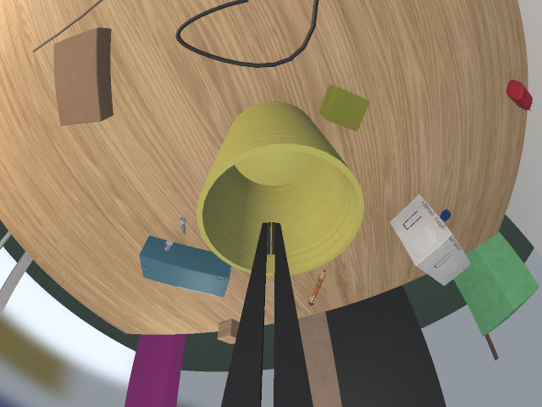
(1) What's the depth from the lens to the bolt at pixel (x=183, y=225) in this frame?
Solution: 24.7 cm.
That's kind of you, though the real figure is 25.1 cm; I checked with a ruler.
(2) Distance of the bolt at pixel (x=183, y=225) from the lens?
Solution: 25.1 cm.
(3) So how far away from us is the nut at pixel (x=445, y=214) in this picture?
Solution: 25.7 cm.
